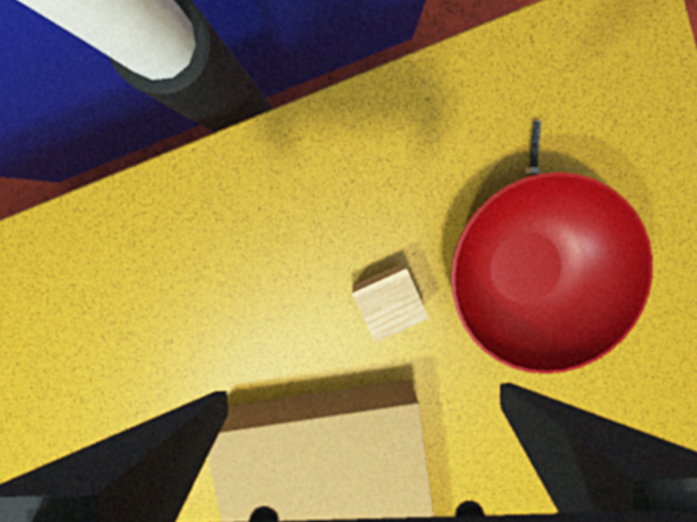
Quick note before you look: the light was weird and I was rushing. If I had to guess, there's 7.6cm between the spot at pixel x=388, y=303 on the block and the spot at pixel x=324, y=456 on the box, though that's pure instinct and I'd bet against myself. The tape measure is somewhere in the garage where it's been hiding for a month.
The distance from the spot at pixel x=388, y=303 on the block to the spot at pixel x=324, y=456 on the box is 15.1cm.
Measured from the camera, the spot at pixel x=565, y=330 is 35.6cm away.
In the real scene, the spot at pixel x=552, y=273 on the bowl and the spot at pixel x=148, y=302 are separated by 39.8cm, point to point.
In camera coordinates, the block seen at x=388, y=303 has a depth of 34cm.
